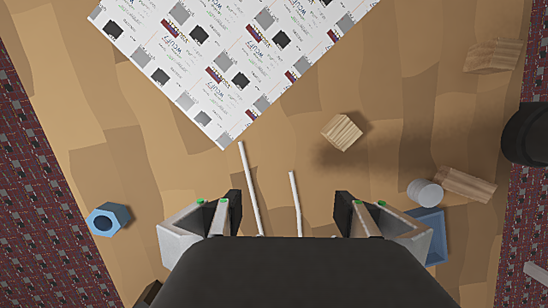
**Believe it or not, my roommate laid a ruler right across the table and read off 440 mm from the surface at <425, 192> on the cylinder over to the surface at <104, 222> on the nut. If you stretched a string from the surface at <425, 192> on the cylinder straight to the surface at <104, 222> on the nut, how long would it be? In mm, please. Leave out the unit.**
440

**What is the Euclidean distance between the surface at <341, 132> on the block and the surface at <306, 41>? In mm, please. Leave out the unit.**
117

